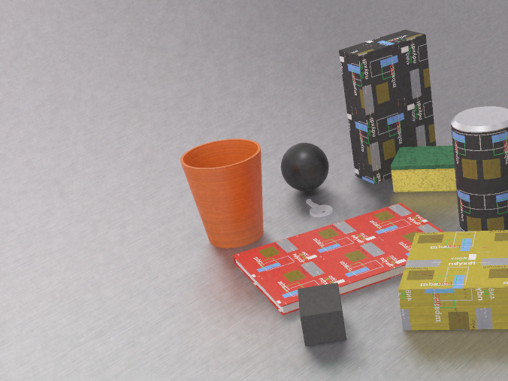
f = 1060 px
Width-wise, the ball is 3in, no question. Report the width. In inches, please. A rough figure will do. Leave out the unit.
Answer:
3
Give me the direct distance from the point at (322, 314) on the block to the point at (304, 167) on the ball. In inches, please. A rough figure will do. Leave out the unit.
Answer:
18
